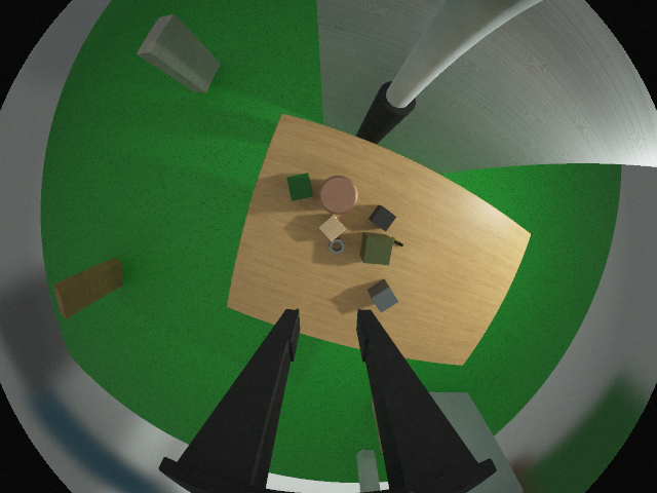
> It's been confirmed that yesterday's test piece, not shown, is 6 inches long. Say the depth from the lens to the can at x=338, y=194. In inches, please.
14 inches
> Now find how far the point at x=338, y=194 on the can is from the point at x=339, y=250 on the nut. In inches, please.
6 inches
